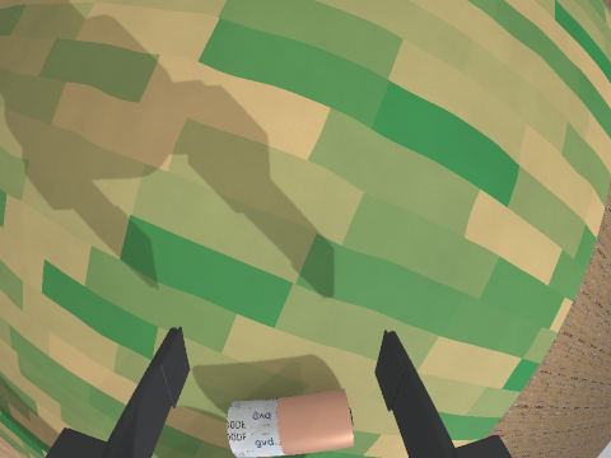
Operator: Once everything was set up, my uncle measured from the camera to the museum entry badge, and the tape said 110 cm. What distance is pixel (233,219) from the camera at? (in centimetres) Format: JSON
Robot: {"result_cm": 12.7}
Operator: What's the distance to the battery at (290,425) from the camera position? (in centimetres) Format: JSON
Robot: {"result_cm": 11.6}
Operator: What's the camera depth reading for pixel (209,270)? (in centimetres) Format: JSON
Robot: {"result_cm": 13}
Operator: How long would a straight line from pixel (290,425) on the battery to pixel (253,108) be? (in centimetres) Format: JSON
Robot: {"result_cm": 14.8}
